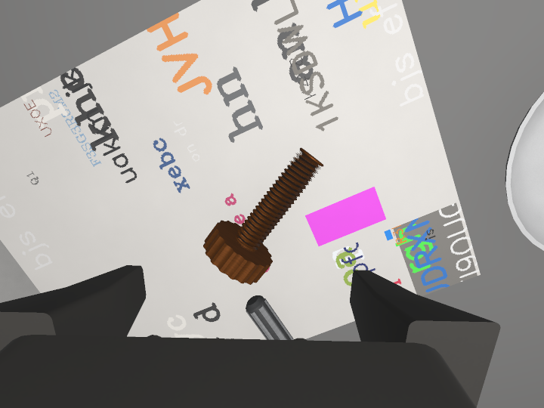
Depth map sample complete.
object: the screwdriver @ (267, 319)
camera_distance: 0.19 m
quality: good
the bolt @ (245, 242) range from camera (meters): 0.16
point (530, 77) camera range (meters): 0.16
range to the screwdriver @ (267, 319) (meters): 0.19
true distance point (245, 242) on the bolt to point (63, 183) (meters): 0.12
